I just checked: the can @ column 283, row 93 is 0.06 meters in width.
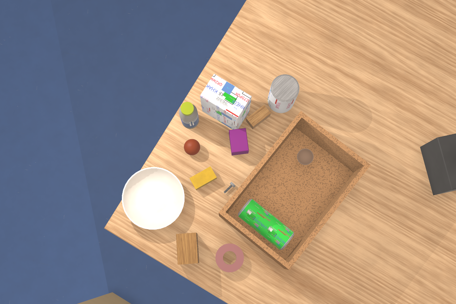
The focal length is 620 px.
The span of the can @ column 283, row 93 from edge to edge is 0.06 meters.
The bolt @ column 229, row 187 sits 1.43 meters from the camera.
